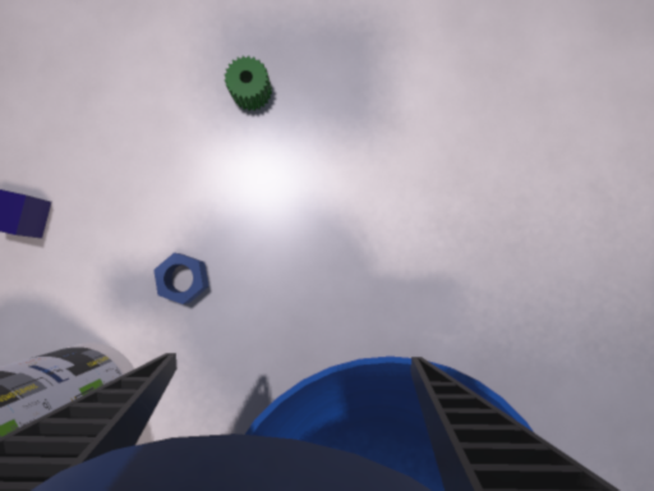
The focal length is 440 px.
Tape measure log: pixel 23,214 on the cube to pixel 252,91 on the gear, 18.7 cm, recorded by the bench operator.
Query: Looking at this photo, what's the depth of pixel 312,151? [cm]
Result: 34.7 cm
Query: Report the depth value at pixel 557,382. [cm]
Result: 33.7 cm
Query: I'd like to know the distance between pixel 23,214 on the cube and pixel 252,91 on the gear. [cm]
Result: 18.7 cm
